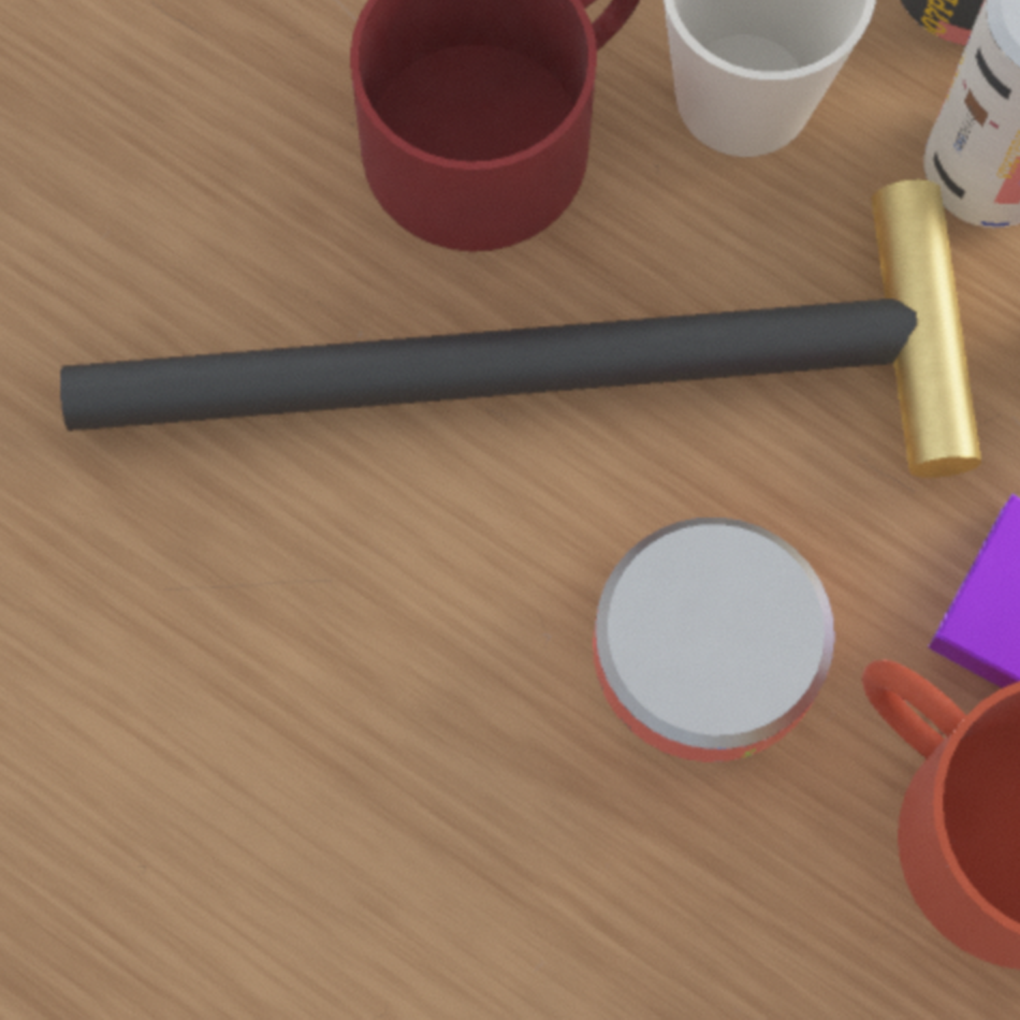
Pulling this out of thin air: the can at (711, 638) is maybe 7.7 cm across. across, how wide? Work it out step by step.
Distance from the camera ≈ 86.7 cm
Edge pixels: (593, 639), (832, 639)
Size in pixels = 832 − 593 = 239 px
Focal length ≈ 2440 px
Real size = distance from the camera × size in pixels ÷ focal length = 86.7 × 239 ÷ 2440 = 8.5 cm
